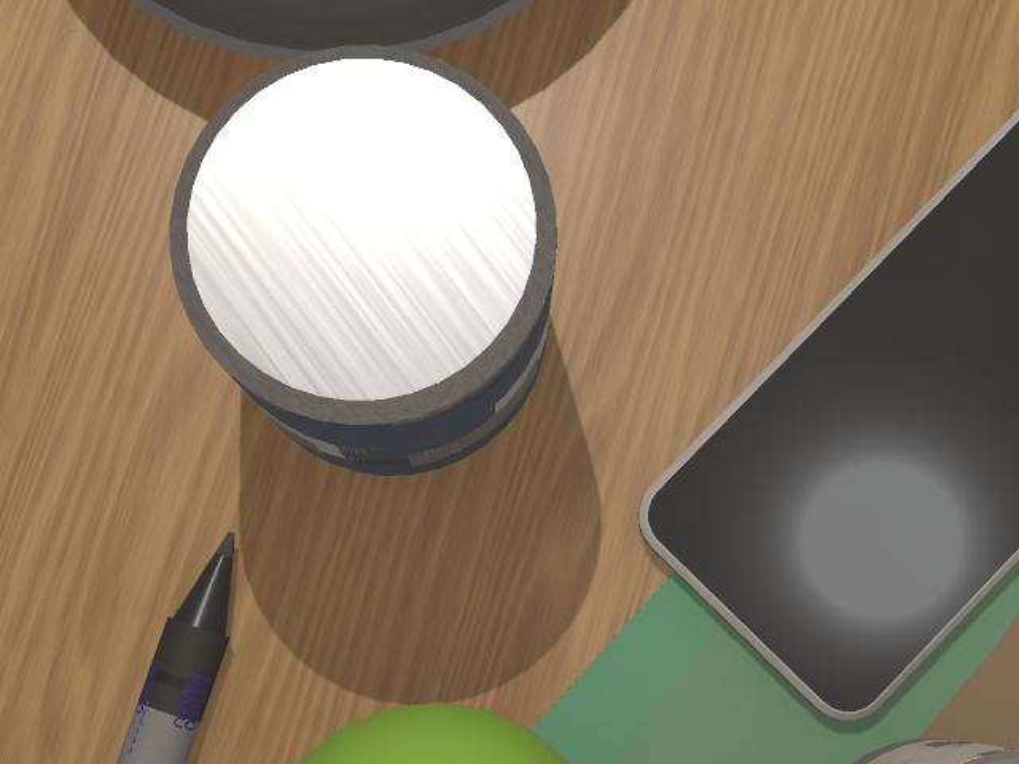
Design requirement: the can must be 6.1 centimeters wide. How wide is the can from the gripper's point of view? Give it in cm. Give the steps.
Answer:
Distance from the camera: about 38.7 cm
Edges: (171, 237), (553, 279)
Size in pixels = sqrt((553 - 171)^2 + (279 - 237)^2) = 384 px
Focal length: about 2040 px
Actual size = distance from the camera * size in pixels / focal length = 38.7 * 384 / 2040 = 7.3 cm
